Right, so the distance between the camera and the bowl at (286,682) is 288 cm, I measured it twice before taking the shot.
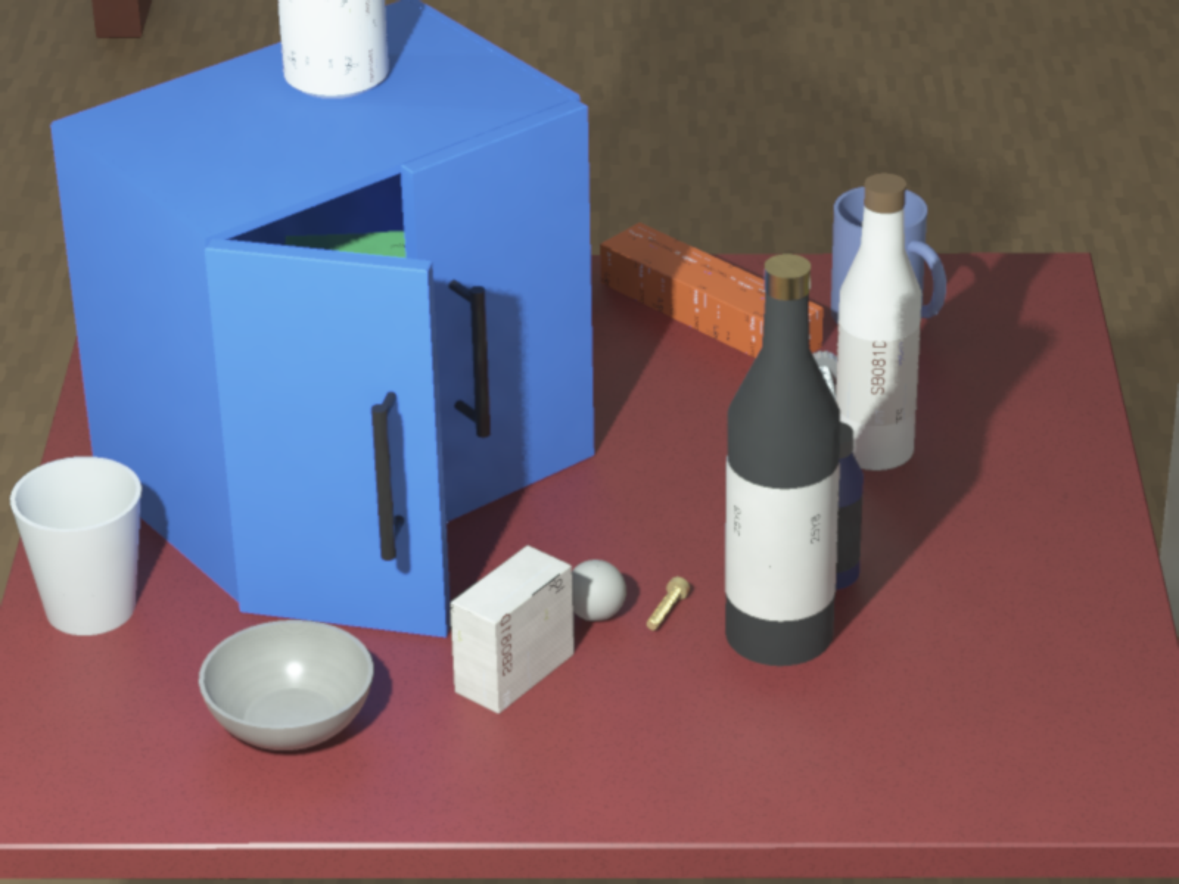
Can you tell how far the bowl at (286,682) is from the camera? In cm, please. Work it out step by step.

Distance ≈ 288.0 cm (your figure)
Answer: 288.0 cm
